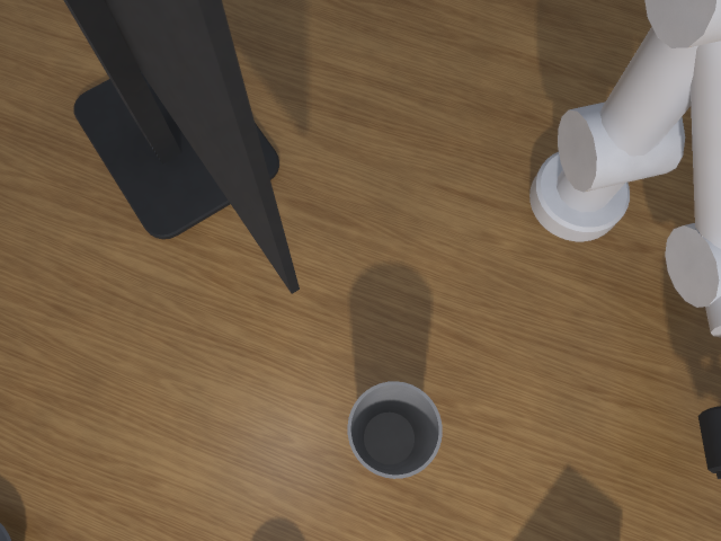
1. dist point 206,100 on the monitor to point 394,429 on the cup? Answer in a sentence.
A straight line from point 206,100 on the monitor to point 394,429 on the cup would be 41.1 cm long.
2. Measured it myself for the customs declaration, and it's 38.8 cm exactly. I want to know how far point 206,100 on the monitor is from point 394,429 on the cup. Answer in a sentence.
The direct distance between point 206,100 on the monitor and point 394,429 on the cup works out to 38.8 cm.
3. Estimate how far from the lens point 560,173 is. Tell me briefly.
The camera is separated from point 560,173 by 65.2 cm.
